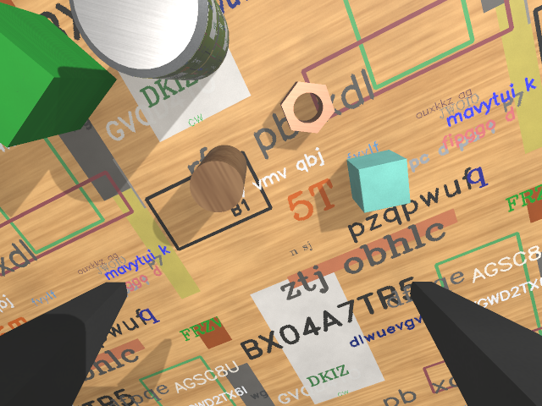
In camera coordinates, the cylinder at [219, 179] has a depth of 238 mm.
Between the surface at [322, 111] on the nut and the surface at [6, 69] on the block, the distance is 214 mm.
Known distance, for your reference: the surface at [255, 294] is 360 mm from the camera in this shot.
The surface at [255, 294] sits 360 mm from the camera.
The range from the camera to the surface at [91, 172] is 306 mm.
